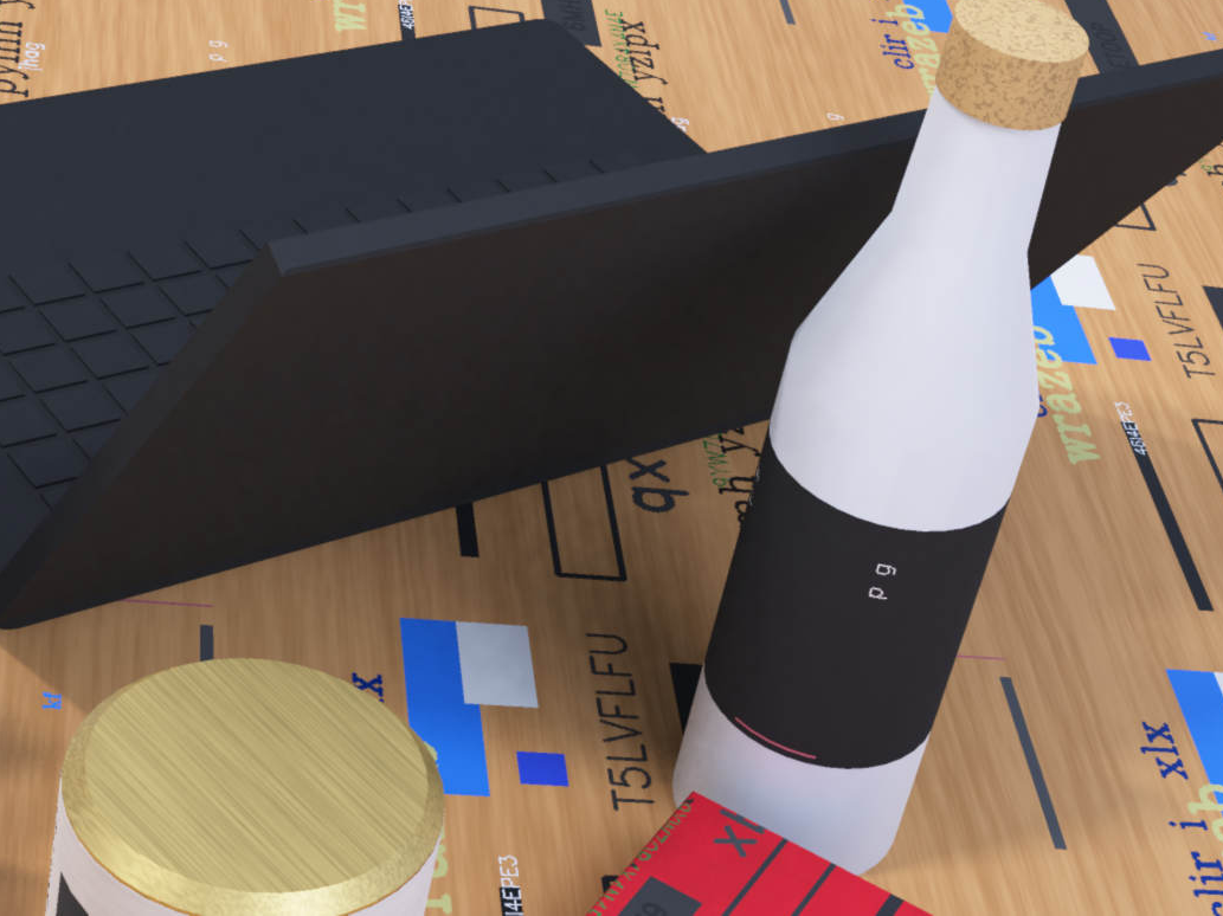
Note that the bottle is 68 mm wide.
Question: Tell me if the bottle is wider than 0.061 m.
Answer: Yes.

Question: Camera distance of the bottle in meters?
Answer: It's 0.768 m away.

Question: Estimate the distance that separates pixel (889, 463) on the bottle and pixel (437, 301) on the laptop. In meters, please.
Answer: 0.125 m

